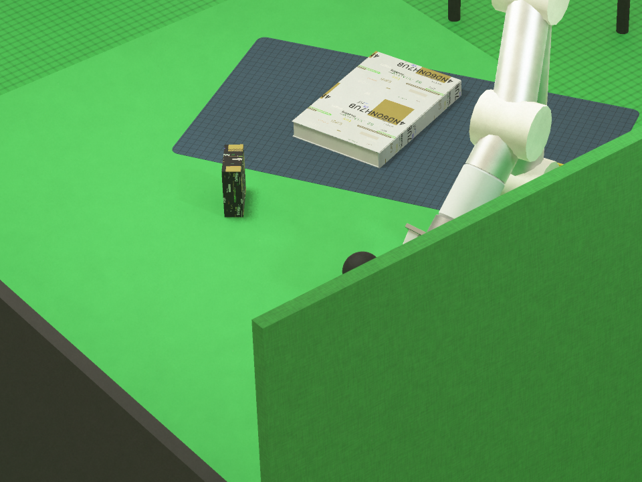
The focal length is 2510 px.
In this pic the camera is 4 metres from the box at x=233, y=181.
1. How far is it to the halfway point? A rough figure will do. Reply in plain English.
It works out to 2 metres.
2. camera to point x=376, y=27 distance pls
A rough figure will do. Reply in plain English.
4.5 metres from the camera.
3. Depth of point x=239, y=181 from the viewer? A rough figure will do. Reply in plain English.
That's 4 metres.
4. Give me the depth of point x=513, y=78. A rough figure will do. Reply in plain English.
The depth is 3.5 metres.
